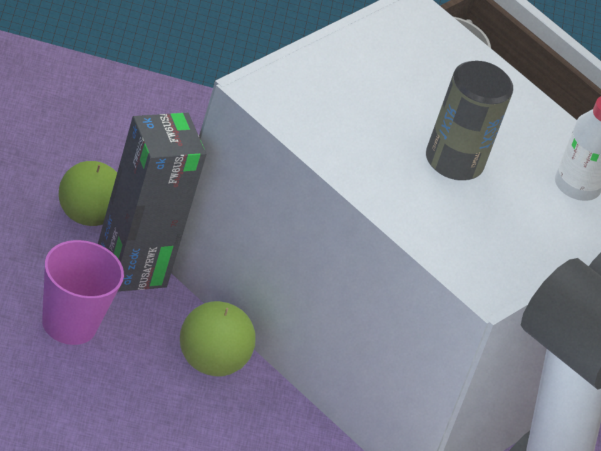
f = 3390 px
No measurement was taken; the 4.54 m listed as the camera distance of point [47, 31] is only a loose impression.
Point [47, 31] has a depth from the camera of 5.49 m.
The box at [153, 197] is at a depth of 3.7 m.
